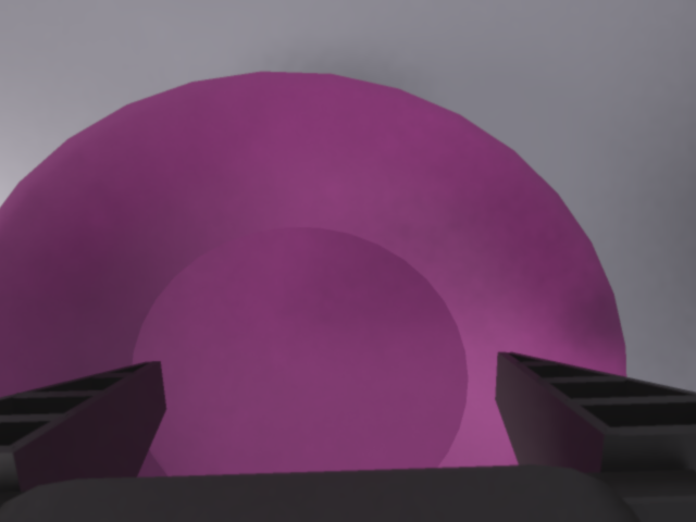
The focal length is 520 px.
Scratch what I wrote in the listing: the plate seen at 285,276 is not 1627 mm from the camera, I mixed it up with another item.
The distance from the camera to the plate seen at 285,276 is 140 mm.
